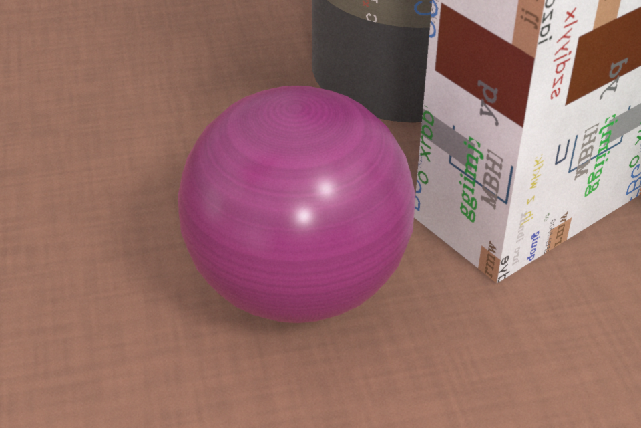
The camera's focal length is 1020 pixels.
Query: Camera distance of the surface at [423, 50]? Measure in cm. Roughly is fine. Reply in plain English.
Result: The surface at [423, 50] has a depth from the camera of 35 cm.
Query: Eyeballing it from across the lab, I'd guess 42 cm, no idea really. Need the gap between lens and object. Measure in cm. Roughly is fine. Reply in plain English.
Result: The camera sees the surface at [423, 50] at a depth of 35 cm.
